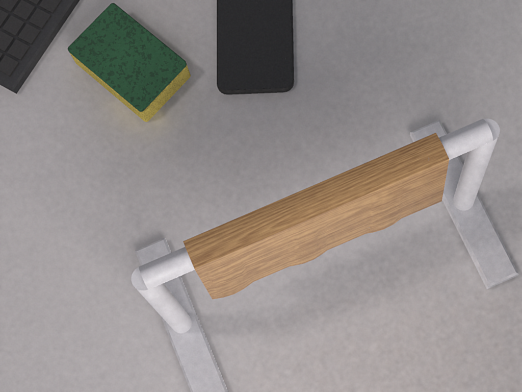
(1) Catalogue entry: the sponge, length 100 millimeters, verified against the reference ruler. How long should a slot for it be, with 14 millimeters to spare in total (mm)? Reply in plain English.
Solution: That would be 114 millimeters.
